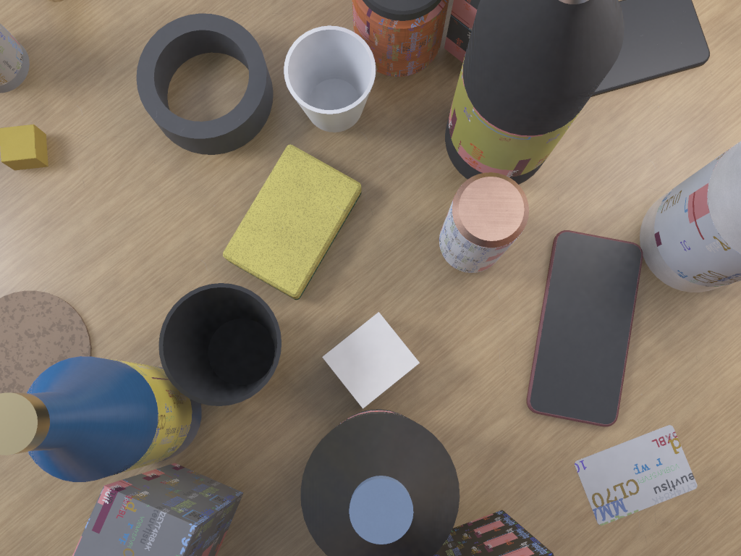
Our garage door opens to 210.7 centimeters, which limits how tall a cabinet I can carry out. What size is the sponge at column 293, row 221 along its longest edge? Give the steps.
Depth ≈ 73.3 cm
Edge pixels: (259, 278), (326, 164)
Span in the image = √((326 − 259)² + (278 − 164)²) = 132 px
Focal length ≈ 910 px
Real span = depth × span in the image / focal length = 73.3 × 132 / 910 = 10.6 cm
